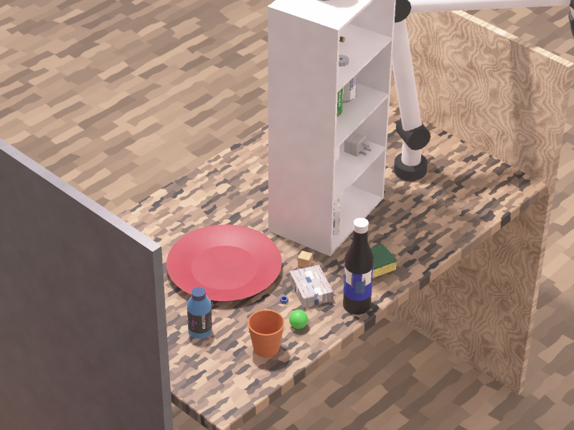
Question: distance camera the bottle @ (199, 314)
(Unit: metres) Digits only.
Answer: 3.05

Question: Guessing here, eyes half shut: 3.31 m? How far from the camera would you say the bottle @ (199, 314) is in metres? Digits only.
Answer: 3.05

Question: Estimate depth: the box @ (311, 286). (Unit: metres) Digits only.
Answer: 3.18

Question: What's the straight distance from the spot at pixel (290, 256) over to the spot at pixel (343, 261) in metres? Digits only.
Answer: 0.12

